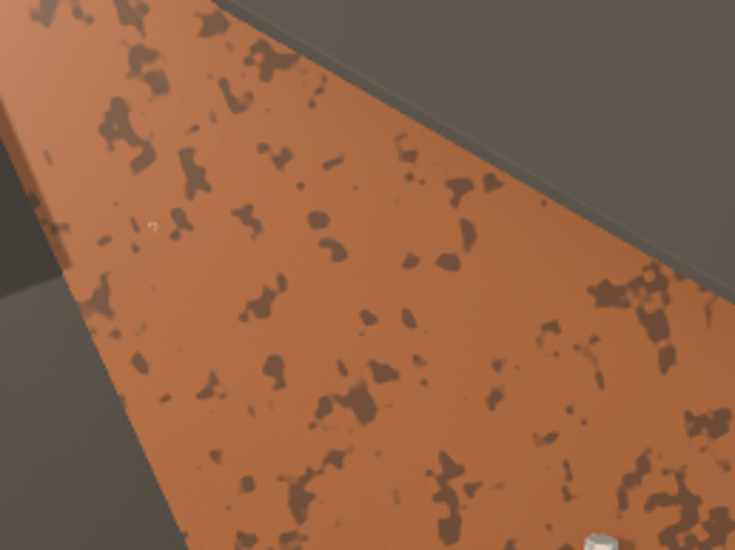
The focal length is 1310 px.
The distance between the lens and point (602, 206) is 17 cm.
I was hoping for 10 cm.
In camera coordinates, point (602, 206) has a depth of 17 cm.
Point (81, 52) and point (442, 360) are 6 cm apart.
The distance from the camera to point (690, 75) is 17 cm.
